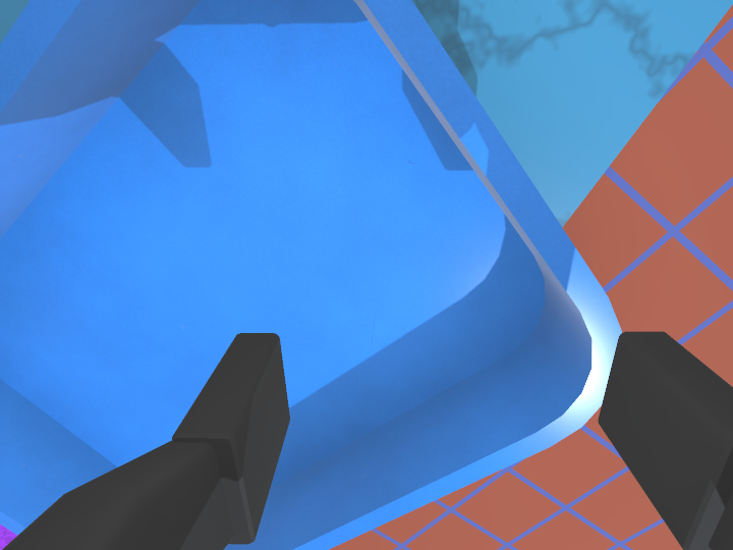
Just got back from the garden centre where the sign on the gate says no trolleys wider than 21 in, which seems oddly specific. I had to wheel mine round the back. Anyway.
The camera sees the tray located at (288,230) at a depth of 6 in.
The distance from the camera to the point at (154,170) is 5 in.
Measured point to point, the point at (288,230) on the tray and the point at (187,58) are 2 in apart.
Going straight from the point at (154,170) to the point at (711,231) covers 7 in.
